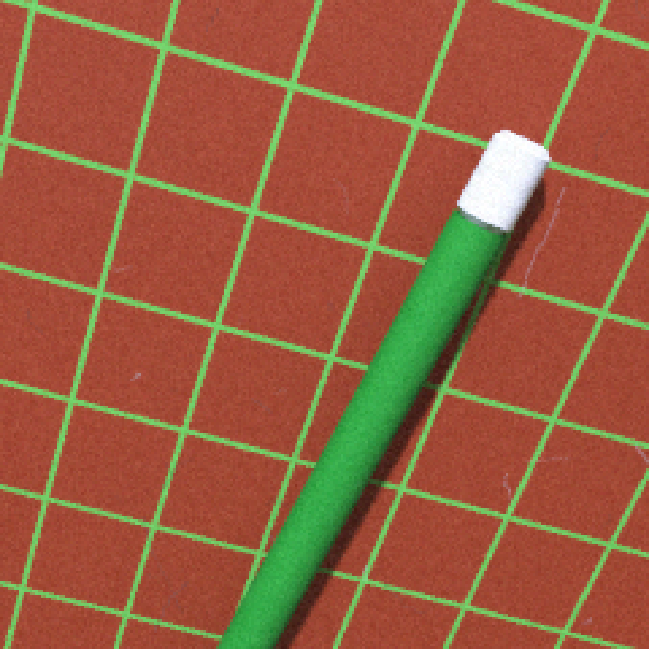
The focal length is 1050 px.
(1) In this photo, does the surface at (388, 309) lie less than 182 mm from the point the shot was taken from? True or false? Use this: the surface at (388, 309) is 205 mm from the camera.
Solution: False.
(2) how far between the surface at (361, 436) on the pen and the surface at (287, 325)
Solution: 26 mm.
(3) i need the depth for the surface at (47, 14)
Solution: 181 mm.
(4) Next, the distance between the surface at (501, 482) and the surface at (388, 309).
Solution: 46 mm.
